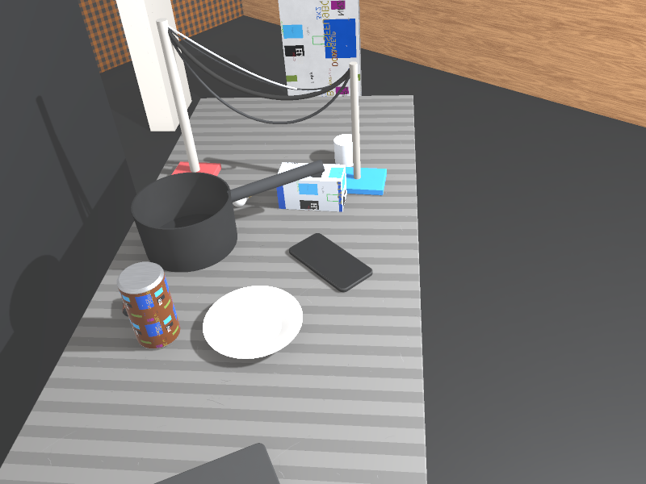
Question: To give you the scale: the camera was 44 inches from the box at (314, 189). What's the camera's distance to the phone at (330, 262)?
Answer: 40.1 inches

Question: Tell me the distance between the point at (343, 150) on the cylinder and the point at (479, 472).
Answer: 35.6 inches

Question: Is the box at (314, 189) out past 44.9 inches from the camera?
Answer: No

